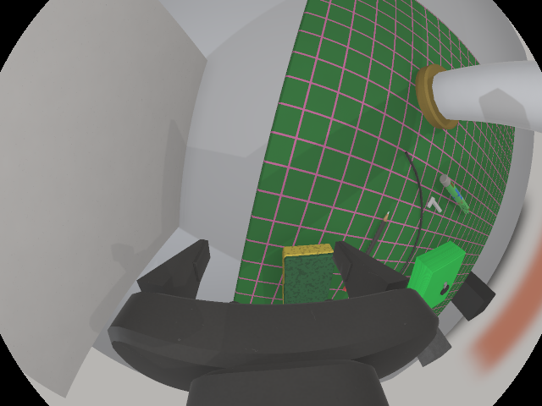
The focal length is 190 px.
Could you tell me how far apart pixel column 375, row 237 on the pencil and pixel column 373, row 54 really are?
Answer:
Approximately 22.4 centimetres.
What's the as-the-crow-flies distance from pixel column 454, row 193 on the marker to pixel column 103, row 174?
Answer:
Approximately 66.7 centimetres.
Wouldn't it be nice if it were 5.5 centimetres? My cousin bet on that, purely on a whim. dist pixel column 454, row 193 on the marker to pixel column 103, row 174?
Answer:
Approximately 66.7 centimetres.
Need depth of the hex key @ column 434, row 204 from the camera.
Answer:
Approximately 19.9 centimetres.
